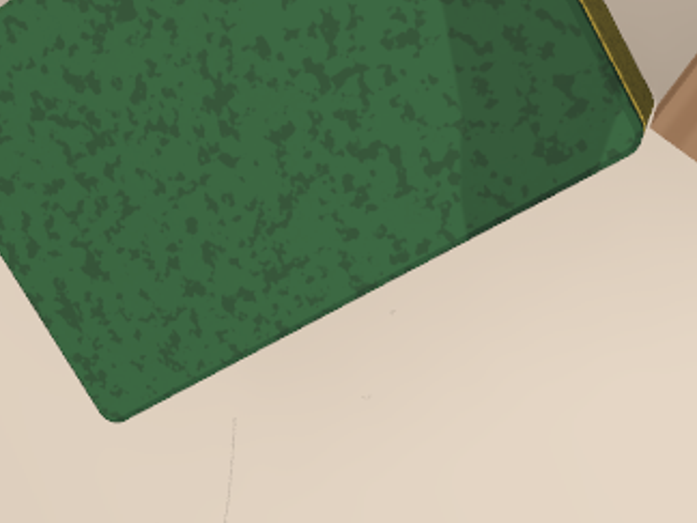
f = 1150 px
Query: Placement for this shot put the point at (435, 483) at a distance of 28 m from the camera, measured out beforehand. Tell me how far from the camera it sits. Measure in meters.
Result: Roughly 0.209 m. The 28 m figure must have the wrong number or unit.
